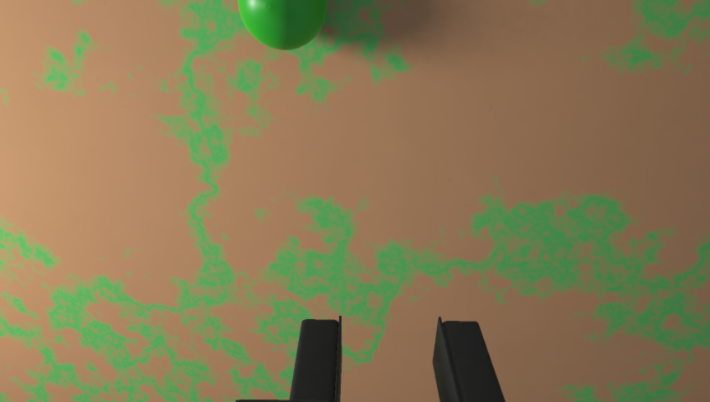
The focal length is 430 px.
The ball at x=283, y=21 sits 18.2 centimetres from the camera.
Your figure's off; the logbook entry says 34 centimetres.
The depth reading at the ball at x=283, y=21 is 34 centimetres.
